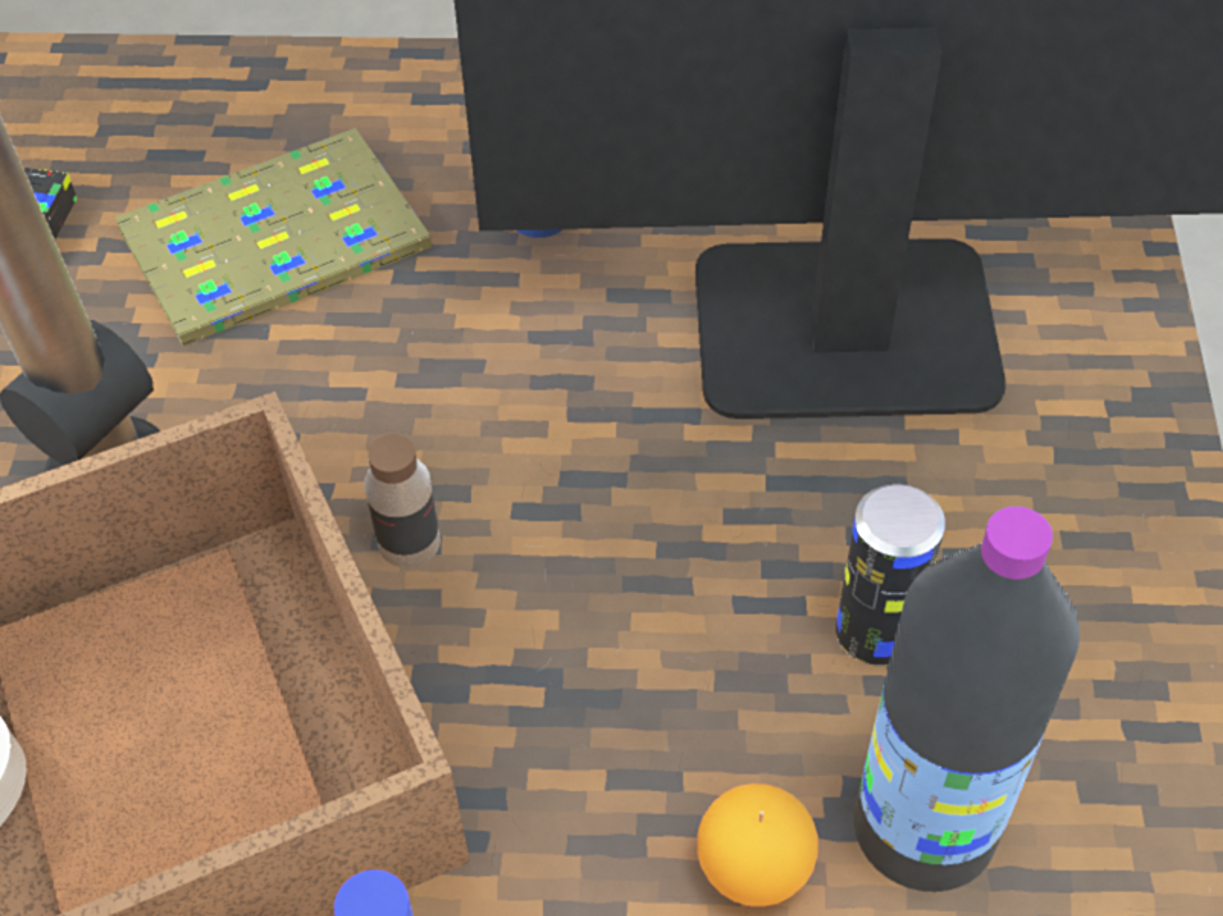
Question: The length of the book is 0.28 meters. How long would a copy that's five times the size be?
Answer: 1.4 meters.

